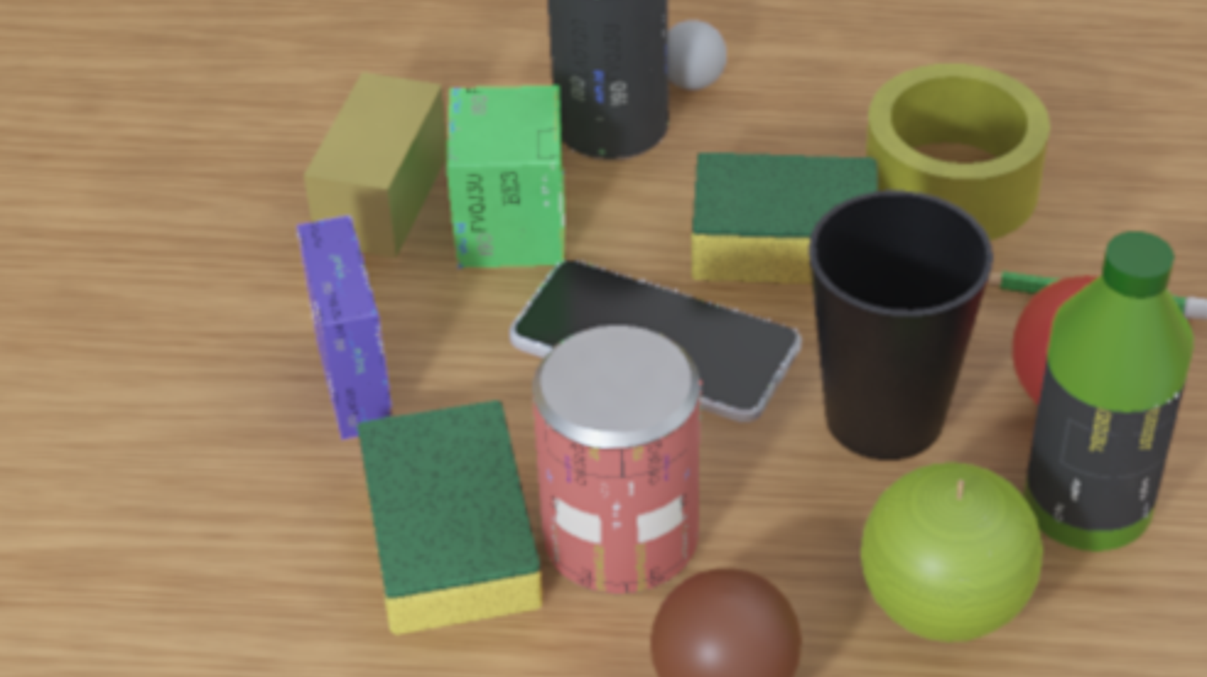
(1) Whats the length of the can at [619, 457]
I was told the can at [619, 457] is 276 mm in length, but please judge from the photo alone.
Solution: ~124 mm
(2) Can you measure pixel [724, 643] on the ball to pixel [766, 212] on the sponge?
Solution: ~301 mm
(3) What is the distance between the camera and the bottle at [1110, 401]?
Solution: ~950 mm
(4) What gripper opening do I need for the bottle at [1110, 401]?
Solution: ~61 mm
